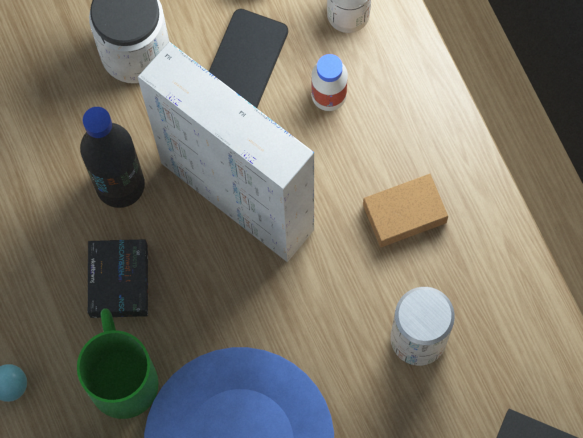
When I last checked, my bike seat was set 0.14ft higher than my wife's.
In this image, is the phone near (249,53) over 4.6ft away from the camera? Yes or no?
yes
